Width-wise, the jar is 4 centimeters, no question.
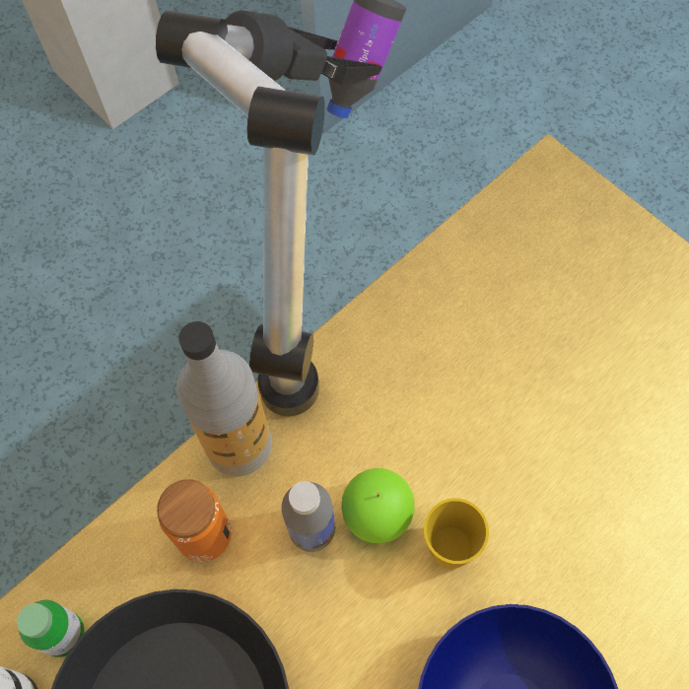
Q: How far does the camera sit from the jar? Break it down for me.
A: Physical size = 4.0 cm (given)
Edge pixels: (167, 536), (220, 505)
Size in the image = √((220 - 167)² + (536 - 505)²) = 61 px
Focal length ≈ 960 px
Depth = focal length · physical size / size in the image = 960 · 4.0 / 61 = 63.0 cm
